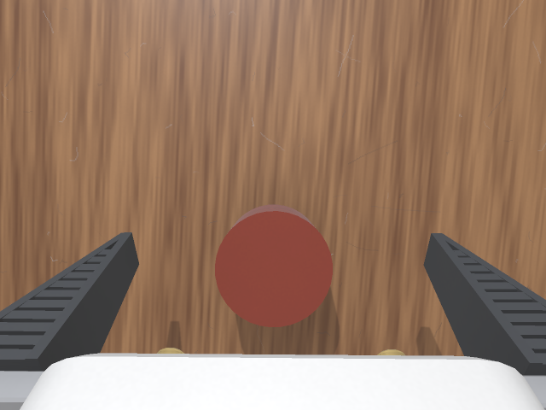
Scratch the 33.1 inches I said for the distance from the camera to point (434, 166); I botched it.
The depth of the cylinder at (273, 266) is 4.6 inches.
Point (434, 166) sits 5.6 inches from the camera.
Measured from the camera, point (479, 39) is 5.5 inches away.
